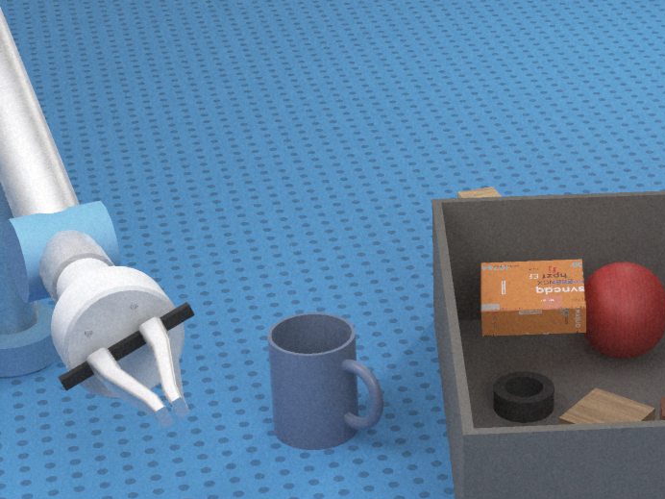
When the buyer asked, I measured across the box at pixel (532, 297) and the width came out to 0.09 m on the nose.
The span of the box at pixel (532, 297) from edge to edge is 0.09 m.
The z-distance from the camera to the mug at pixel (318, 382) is 1.49 m.
